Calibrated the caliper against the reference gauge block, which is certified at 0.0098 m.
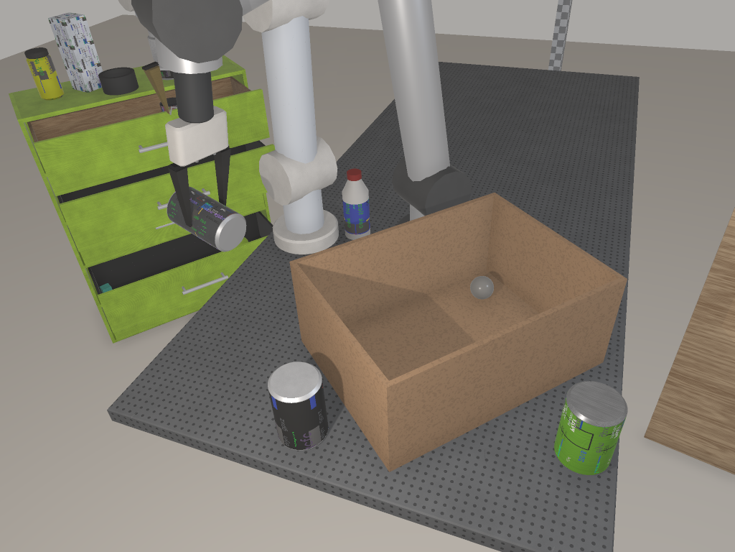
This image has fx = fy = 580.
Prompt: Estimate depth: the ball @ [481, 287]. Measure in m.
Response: 1.038 m

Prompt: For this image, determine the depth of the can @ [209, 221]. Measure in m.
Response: 0.895 m

